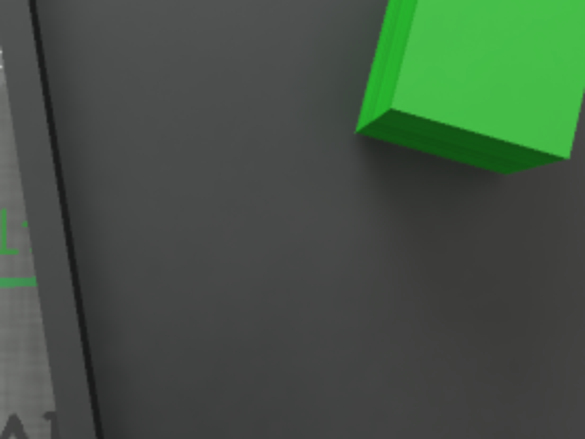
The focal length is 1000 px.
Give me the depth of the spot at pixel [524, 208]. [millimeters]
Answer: About 186 millimetres.
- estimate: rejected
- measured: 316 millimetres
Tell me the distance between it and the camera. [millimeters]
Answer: 316 millimetres.
